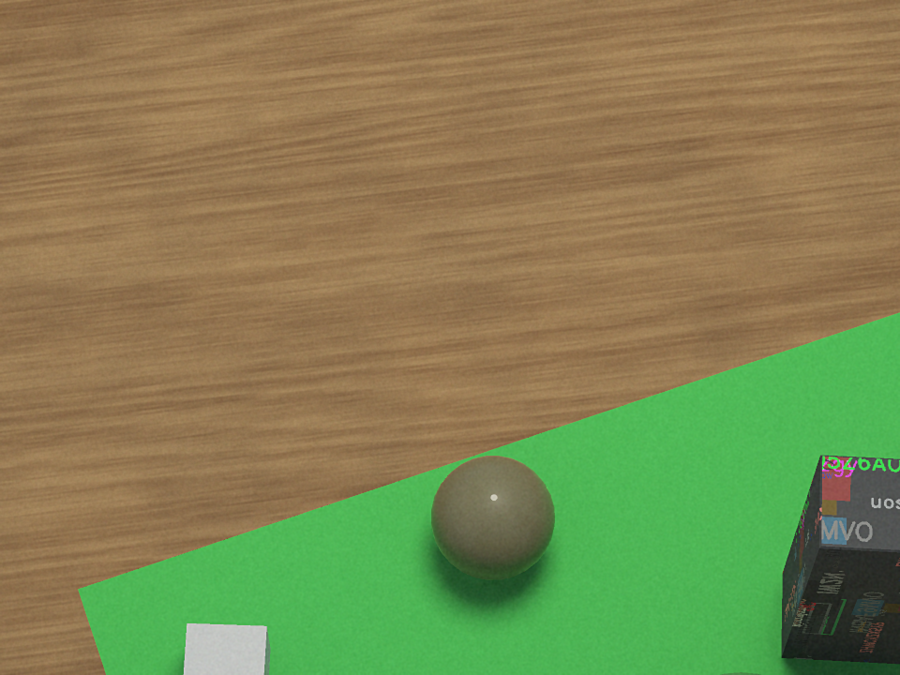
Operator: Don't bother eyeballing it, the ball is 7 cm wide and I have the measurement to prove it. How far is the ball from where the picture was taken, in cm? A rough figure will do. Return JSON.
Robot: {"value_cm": 186}
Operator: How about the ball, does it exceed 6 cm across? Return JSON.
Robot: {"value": true}
